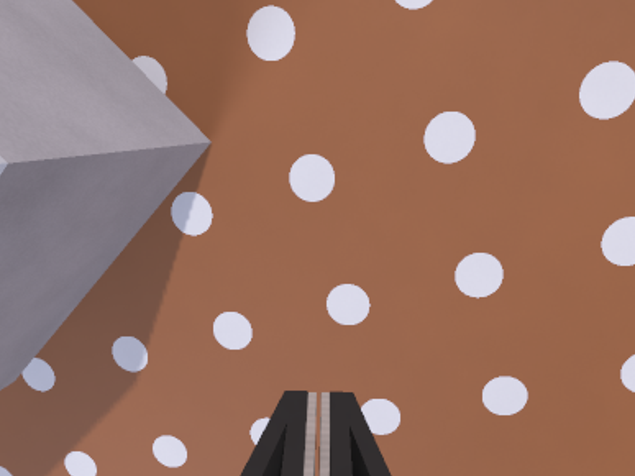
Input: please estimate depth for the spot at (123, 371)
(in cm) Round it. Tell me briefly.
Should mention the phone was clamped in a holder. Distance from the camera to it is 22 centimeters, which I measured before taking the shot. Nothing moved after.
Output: That's 22 centimeters.
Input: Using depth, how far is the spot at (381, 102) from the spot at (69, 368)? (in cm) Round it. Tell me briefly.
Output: Straight line: 16 centimeters.
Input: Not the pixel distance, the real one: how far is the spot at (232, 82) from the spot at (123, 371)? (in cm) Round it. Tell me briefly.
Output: 12 centimeters
